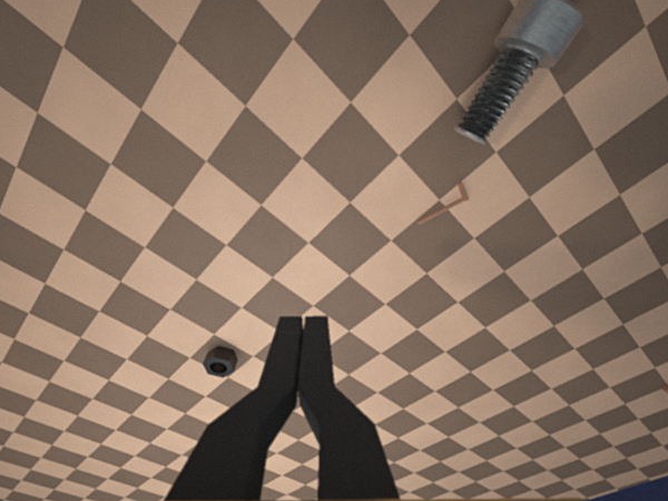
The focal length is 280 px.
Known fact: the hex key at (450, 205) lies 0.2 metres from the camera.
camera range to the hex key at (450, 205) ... 0.2 metres
